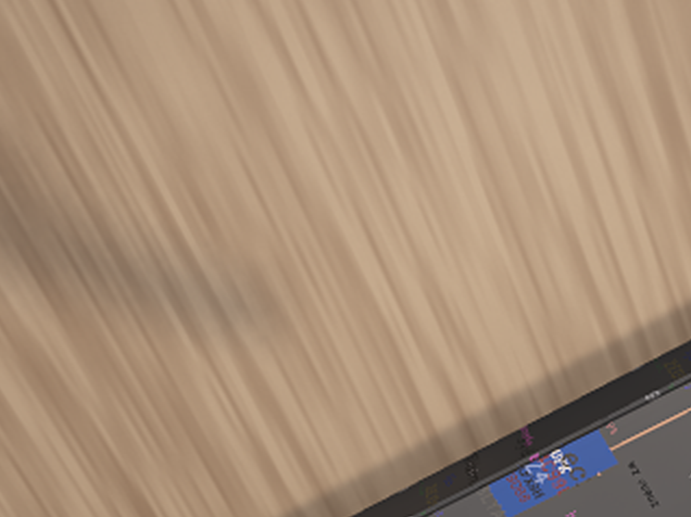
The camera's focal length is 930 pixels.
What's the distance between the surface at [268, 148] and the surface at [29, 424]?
77 millimetres
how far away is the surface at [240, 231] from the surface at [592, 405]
78 millimetres
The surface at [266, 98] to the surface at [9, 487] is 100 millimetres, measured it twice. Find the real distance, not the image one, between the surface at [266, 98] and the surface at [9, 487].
100 millimetres
